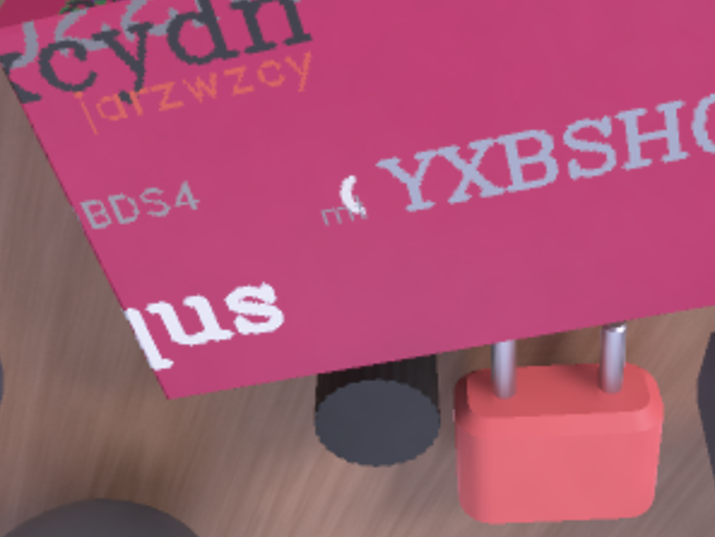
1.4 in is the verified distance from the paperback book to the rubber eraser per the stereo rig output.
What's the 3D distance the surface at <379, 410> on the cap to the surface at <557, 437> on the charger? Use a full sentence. The Euclidean distance from the surface at <379, 410> on the cap to the surface at <557, 437> on the charger measures 1.3 in.
